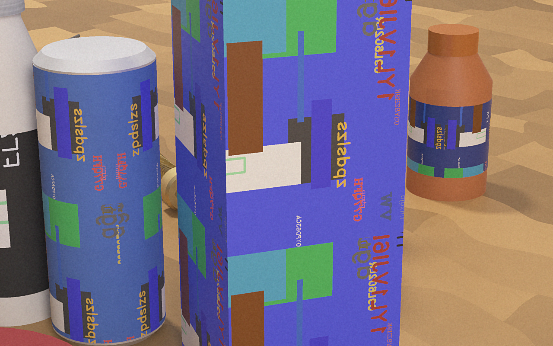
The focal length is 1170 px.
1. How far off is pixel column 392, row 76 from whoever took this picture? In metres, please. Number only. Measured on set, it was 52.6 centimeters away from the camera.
0.526
